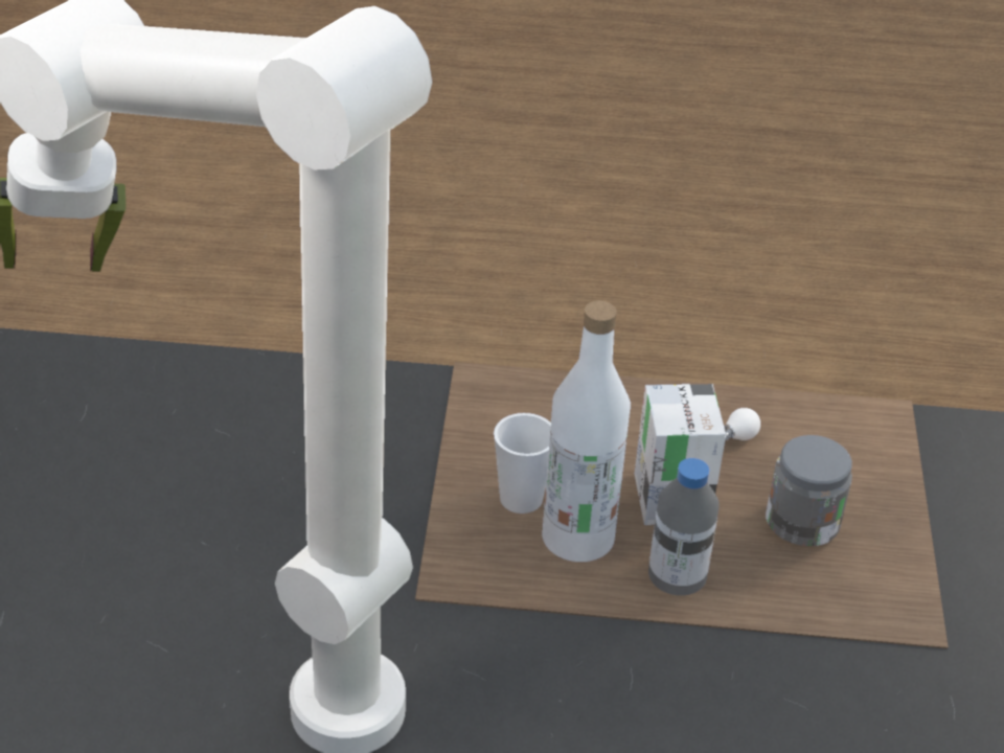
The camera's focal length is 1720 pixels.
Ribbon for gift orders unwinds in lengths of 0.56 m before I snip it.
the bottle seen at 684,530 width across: 0.06 m
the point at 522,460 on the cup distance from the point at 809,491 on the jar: 0.3 m
